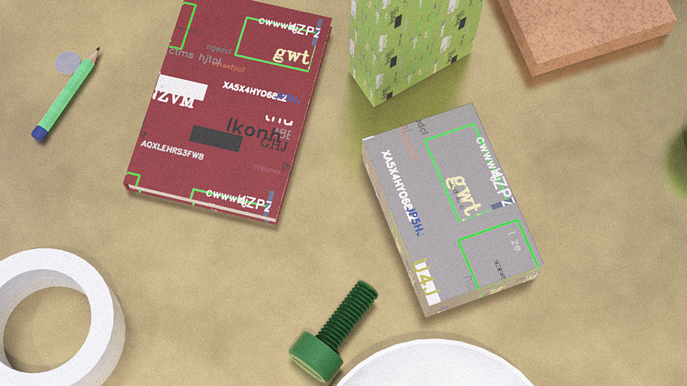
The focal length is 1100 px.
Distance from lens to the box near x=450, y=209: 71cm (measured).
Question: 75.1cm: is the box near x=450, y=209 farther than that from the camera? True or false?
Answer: False.

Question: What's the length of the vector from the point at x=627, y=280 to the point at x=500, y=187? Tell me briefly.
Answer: 10.6cm

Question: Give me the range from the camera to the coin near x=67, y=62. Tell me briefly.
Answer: The camera is 77.7cm from the coin near x=67, y=62.

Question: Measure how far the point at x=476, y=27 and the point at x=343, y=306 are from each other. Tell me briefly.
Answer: Straight line: 21.1cm.

